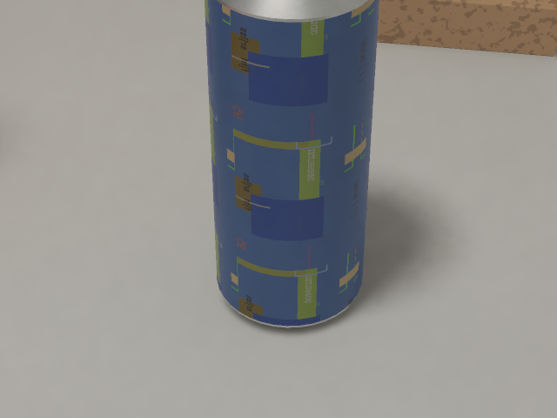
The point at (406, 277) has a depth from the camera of 46.2cm.
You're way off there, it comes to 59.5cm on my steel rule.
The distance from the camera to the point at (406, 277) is 59.5cm.
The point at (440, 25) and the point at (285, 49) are 28.6cm apart.
